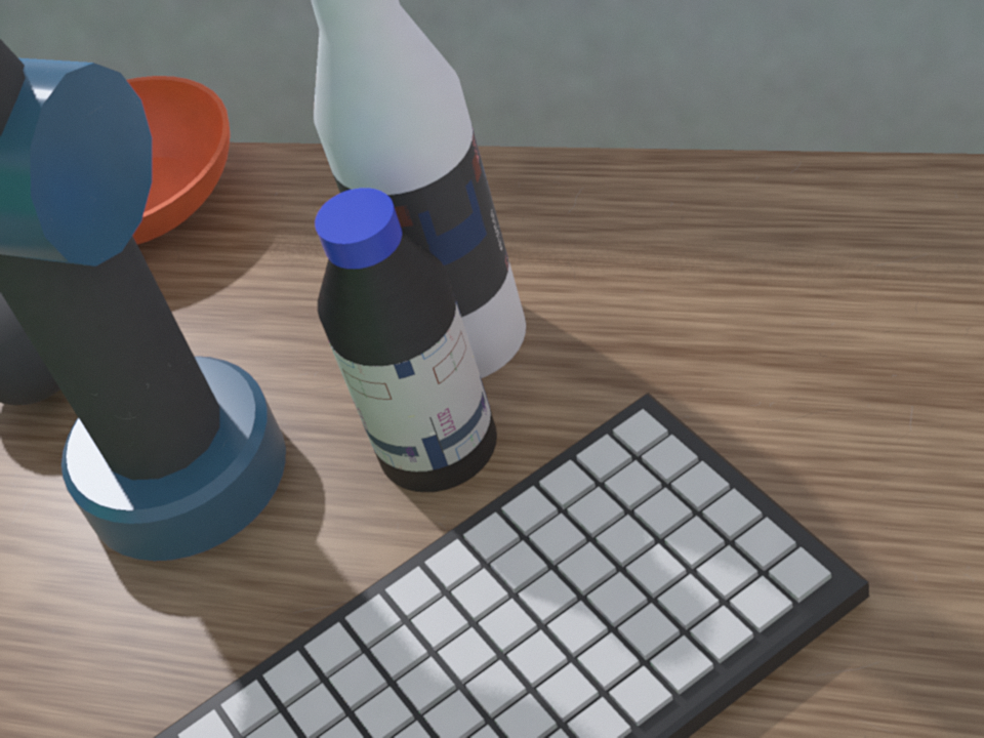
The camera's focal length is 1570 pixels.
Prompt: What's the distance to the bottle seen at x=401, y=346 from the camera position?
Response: 59.9 centimeters.

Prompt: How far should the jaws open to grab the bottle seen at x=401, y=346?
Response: 5.1 centimeters.

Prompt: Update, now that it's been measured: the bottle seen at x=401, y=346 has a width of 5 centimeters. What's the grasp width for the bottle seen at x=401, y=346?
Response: 5 centimeters.

